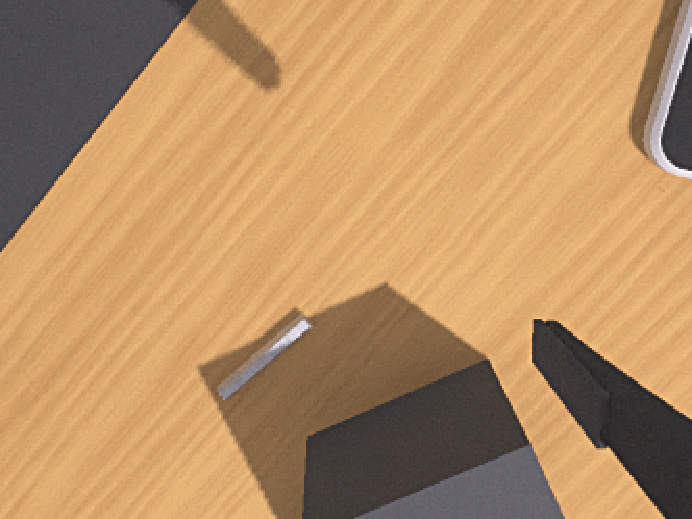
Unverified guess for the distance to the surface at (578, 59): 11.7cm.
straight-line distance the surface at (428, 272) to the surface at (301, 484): 7.5cm
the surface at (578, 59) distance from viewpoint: 21.3cm
